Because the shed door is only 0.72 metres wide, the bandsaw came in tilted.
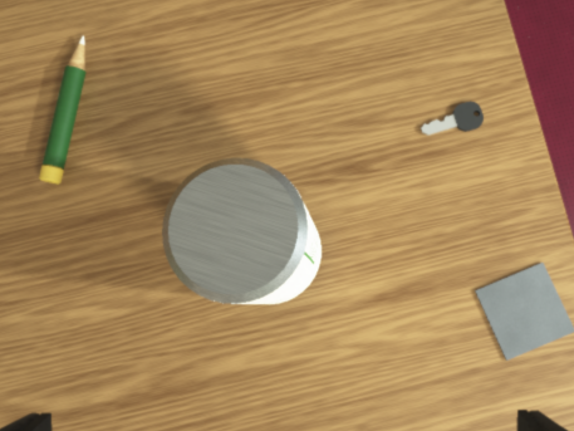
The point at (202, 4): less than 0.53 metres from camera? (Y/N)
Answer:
Y
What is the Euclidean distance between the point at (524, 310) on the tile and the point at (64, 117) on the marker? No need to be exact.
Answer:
0.32 metres
